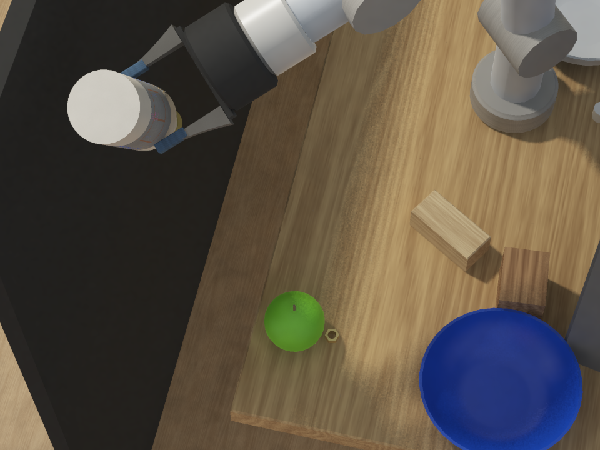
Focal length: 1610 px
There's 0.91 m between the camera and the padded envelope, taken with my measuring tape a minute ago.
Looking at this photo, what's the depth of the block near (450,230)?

1.68 m, roughly.

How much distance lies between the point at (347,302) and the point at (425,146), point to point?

Around 0.21 m.

